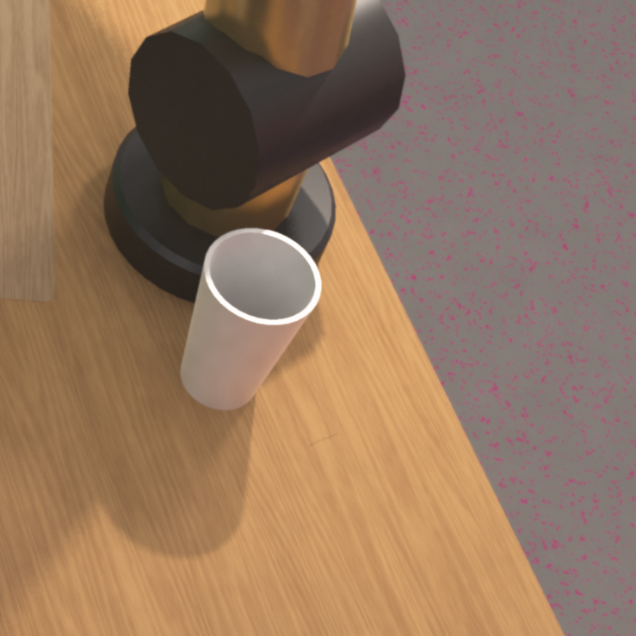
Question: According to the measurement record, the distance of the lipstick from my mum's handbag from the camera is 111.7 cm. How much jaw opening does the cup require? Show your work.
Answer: Depth: about 107.5 cm
Edges: (198, 289), (285, 348)
Span in pixels = sqrt((285 - 198)^2 + (348 - 289)^2) = 105 px
Focal length: about 1930 px
Physical span = depth * span in pixels / focal length = 107.5 * 105 / 1930 = 5.8 cm
